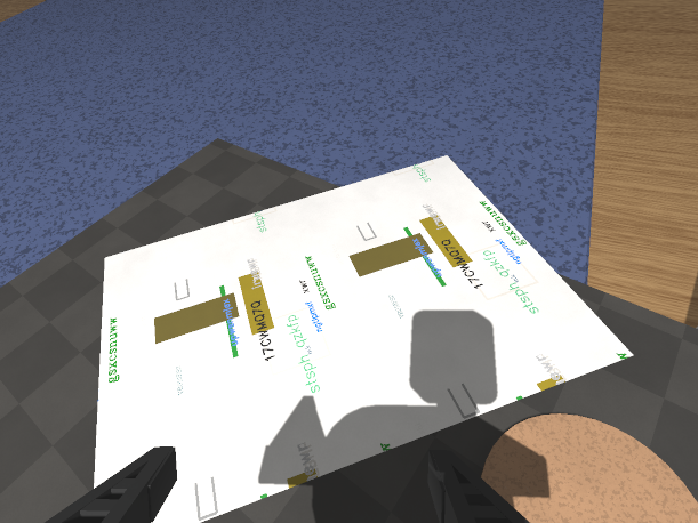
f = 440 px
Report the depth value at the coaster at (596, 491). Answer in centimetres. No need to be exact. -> around 21 centimetres
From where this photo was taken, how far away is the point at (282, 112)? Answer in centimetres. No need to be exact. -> around 46 centimetres
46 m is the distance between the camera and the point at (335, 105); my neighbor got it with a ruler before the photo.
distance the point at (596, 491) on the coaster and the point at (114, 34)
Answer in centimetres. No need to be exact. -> around 81 centimetres
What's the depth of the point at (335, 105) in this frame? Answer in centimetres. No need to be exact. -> That 46 m doesn't fit this picture. I'd estimate 46 centimetres.
